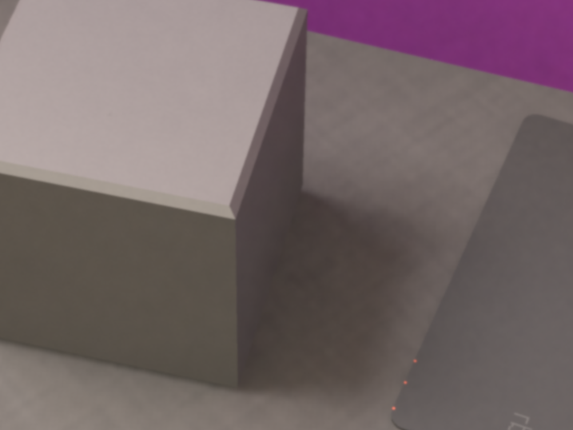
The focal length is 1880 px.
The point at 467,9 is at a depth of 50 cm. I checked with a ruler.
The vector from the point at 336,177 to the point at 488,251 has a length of 5 cm.
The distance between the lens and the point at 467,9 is 50 cm.
